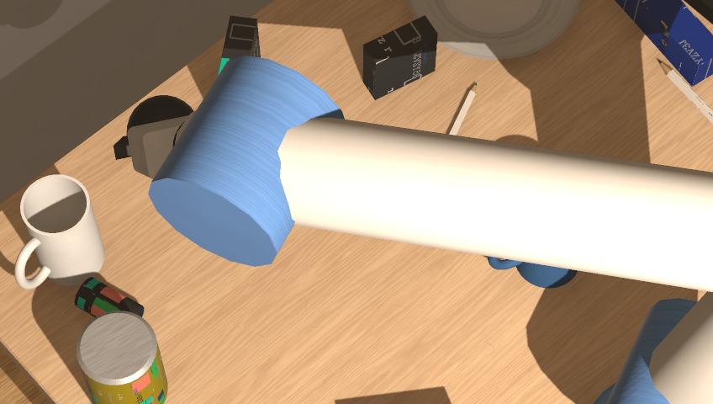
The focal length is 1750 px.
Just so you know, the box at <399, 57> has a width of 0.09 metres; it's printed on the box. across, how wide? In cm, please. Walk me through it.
Actual size ≈ 9.0 cm (given)
No estimate is needed, so the answer is 9.0 cm.
